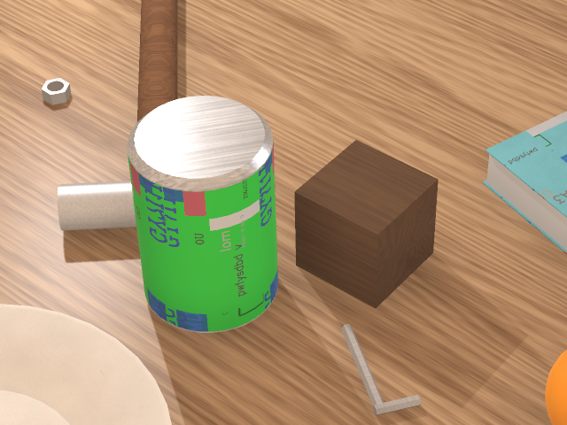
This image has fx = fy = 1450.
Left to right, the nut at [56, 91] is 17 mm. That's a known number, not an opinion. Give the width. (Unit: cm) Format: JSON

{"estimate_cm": 1.7}

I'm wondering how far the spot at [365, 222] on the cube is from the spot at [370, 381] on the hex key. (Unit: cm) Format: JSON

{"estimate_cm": 8.1}

